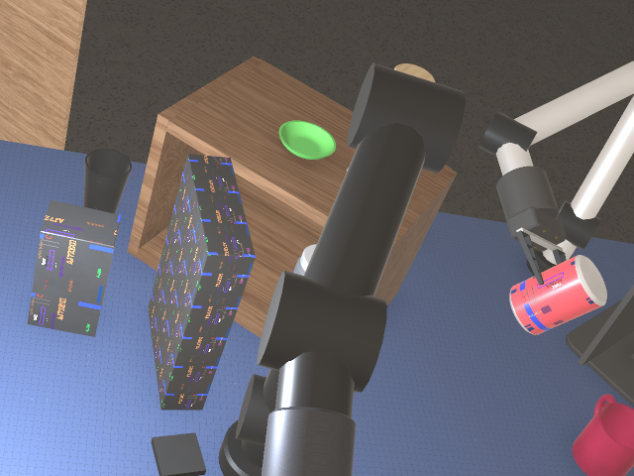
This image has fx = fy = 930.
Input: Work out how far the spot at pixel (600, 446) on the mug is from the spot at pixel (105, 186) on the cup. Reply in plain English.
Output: Around 78.8 centimeters.
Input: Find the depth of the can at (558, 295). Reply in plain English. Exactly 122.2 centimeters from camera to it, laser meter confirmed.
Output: The camera is 122.2 centimeters from the can at (558, 295).
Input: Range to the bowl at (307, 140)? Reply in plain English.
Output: It's 127.1 centimeters away.
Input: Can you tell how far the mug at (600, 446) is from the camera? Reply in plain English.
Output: The camera is 128.8 centimeters from the mug at (600, 446).
